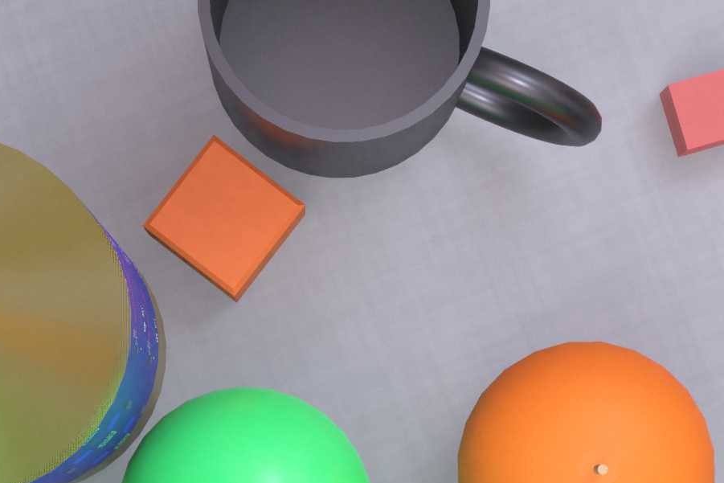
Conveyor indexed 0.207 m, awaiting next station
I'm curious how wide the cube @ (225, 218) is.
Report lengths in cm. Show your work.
Depth ≈ 71.3 cm
Endpoints: (177, 181), (273, 255)
Span in pixels = √((273 - 177)² + (255 - 181)²) = 121 px
Focal length ≈ 2710 px
Real span = depth · span in pixels / focal length = 71.3 · 121 / 2710 = 3.2 cm
